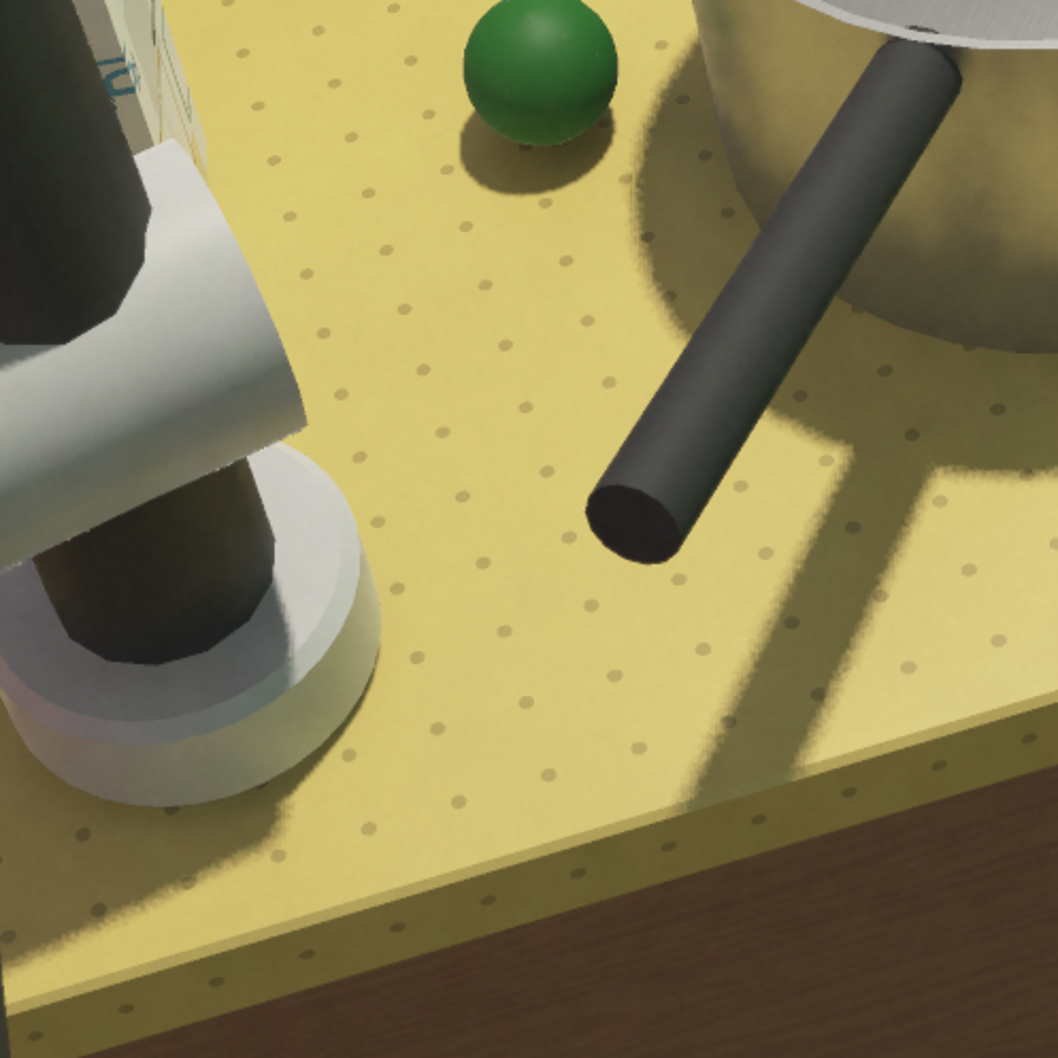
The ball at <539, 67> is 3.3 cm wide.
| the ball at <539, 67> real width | 3.3 cm |
